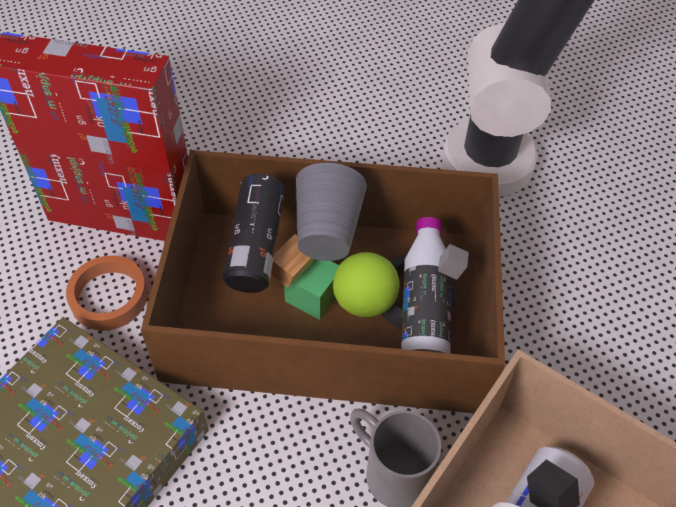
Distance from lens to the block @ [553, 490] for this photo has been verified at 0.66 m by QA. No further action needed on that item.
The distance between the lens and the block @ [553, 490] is 0.66 m.
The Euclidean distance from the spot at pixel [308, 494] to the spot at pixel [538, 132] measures 0.545 m.
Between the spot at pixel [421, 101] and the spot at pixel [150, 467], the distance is 0.587 m.
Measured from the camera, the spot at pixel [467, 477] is 0.762 m away.
